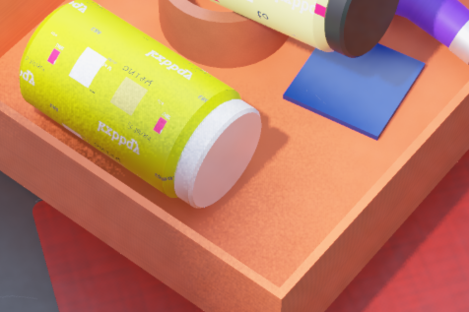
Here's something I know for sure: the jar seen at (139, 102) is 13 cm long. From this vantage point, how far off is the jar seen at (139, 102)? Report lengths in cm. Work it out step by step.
Real span ≈ 13.0 cm, as given
Endpoints: (34, 31), (243, 171)
Apparent span = √((243 - 34)² + (171 - 31)²) = 252 px
Focal length ≈ 1650 px
Distance from the camera = focal length · real span / apparent span = 1650 · 13.0 / 252 = 85.1 cm
